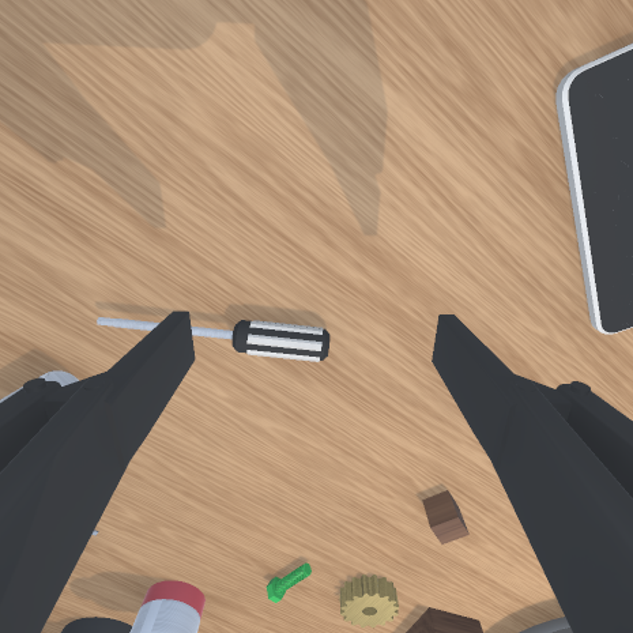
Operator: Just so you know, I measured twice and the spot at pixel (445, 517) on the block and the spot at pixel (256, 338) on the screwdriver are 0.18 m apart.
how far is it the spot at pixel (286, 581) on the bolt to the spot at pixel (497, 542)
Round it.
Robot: Around 0.17 m
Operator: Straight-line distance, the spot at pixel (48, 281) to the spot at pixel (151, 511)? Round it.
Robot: Around 0.18 m
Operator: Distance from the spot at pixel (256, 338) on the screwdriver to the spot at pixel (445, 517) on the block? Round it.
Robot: 0.18 m
